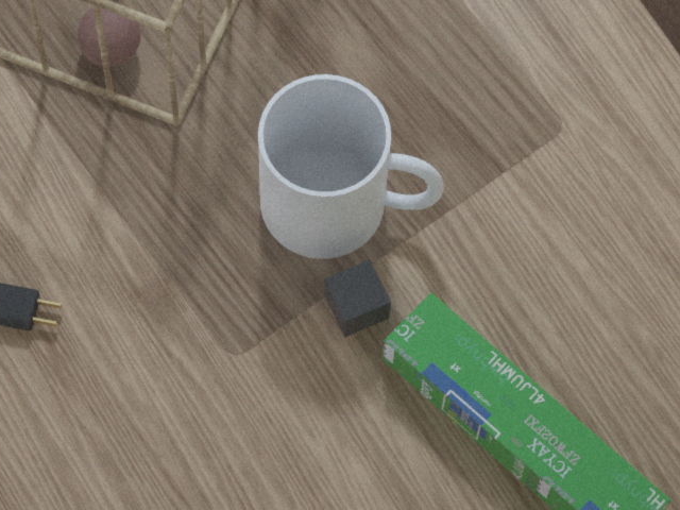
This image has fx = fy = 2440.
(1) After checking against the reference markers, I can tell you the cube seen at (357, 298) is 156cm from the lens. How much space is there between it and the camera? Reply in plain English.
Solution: No need to estimate: it's 156cm.
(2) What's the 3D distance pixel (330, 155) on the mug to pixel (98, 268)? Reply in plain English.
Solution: Straight line: 17cm.
